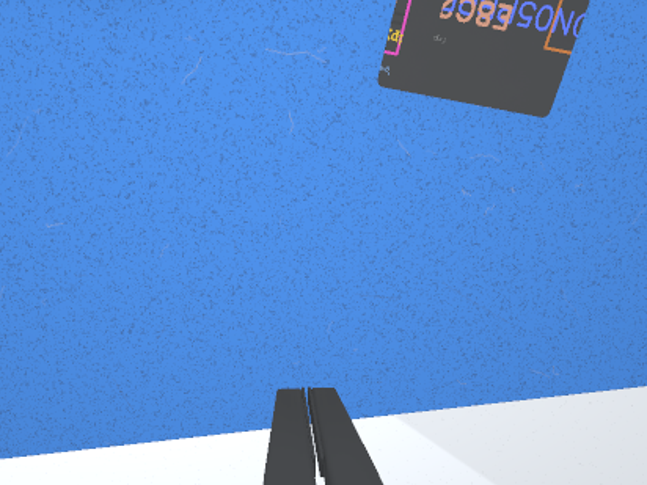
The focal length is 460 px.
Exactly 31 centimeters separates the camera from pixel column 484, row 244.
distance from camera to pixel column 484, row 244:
31 centimeters
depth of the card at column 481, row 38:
27 centimeters
